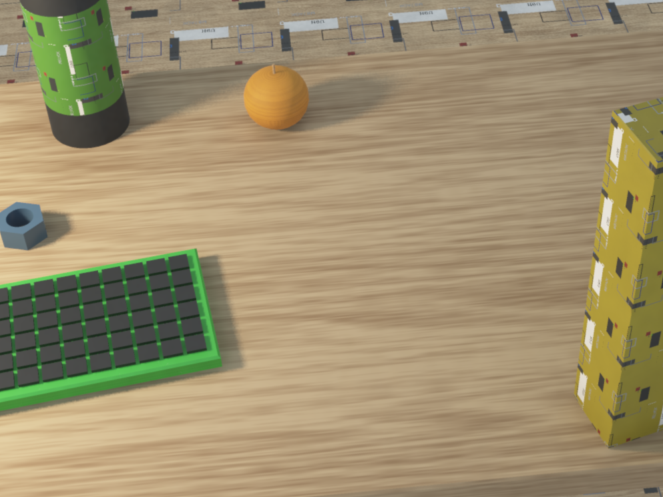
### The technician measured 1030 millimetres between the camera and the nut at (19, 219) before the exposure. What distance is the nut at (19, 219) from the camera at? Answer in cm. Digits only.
103

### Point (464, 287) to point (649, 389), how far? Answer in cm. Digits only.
18.4

